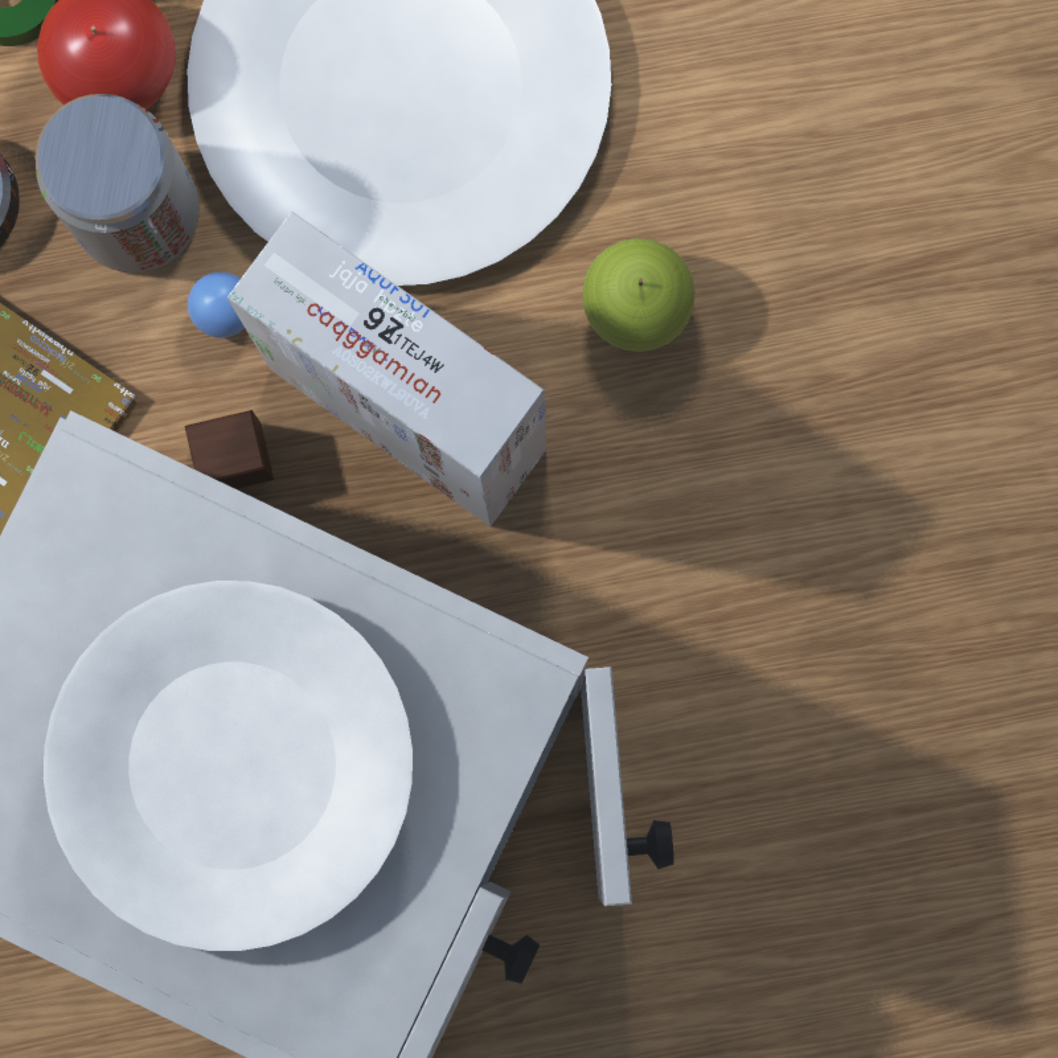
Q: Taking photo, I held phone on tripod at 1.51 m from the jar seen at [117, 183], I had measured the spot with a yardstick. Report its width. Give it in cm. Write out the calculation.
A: Depth: about 151.0 cm (from the question)
Opposite edges: (60, 220), (173, 146)
Size in the image = sqrt((173 - 60)^2 + (220 - 146)^2) = 135 px
Focal length: about 2660 px
Actual size = depth * size in the image / focal length = 151.0 * 135 / 2660 = 7.7 cm
